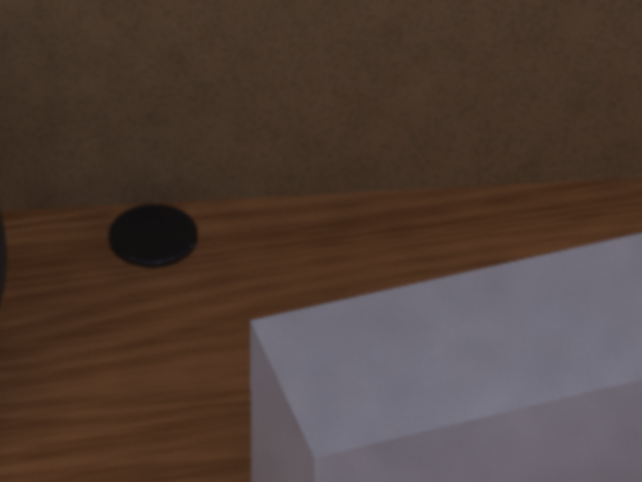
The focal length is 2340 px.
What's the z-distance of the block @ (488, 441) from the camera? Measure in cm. 42.7 cm
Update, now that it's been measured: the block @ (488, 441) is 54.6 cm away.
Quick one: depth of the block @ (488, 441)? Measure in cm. 54.6 cm
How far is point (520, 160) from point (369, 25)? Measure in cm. 7.2 cm
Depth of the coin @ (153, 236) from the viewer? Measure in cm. 69.5 cm
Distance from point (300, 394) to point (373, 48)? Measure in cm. 16.5 cm
